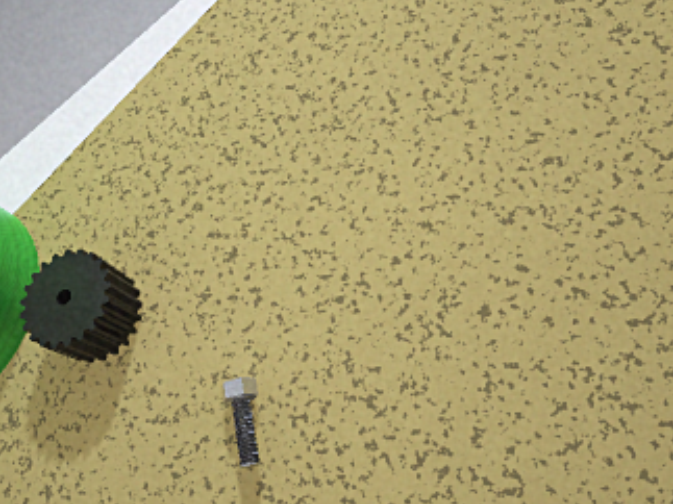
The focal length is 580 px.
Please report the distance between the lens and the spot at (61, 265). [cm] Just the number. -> 17.5
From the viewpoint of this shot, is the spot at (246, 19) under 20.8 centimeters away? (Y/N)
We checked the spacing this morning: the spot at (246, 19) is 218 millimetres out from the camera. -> N
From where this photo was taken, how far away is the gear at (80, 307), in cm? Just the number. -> 16.2
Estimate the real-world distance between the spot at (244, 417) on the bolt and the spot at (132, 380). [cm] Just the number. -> 4.3
